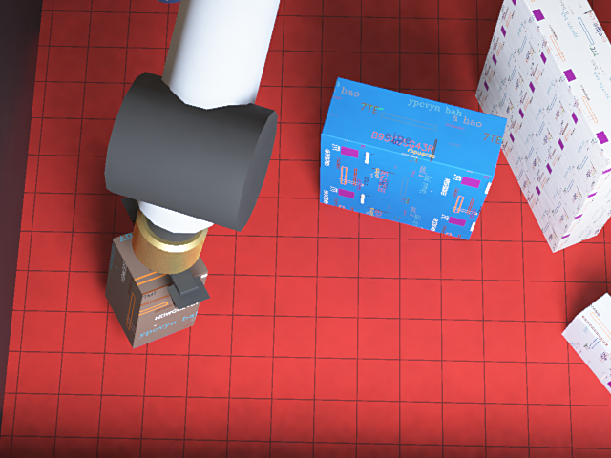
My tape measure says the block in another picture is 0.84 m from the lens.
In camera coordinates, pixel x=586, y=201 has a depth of 1.23 m.
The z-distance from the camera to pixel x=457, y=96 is 1.45 m.
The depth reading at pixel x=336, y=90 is 1.24 m.
